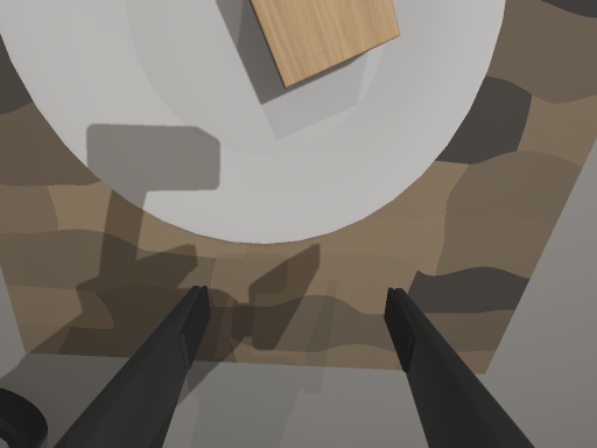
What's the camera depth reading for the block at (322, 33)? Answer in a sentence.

I'd say 4.6 inches.

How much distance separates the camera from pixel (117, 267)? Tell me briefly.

8.2 inches or so.

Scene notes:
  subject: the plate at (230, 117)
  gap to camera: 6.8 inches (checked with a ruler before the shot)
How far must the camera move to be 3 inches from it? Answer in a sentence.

Going by the figure you gave, it's 3.8 inches.

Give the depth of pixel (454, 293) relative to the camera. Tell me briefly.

9.2 inches from the camera.

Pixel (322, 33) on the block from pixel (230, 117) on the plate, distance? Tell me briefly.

Straight line: 2.9 inches.

